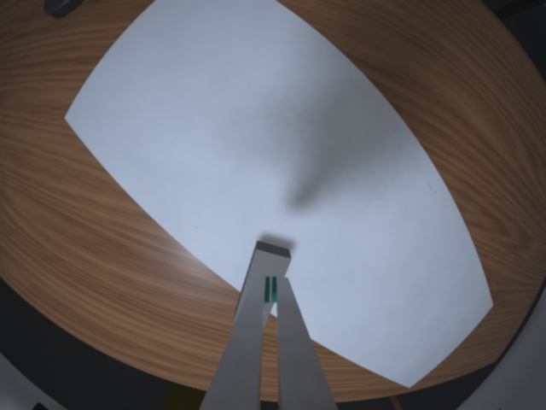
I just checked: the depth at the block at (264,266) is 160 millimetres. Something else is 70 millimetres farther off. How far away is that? 230 millimetres
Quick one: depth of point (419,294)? 199 millimetres
